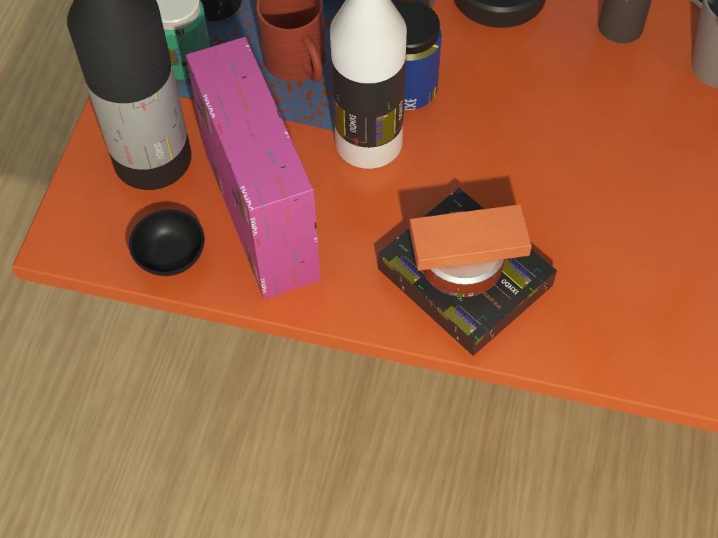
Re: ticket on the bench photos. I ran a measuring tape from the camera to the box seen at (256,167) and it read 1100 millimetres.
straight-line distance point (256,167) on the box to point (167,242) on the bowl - 198 millimetres
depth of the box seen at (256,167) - 1100 millimetres
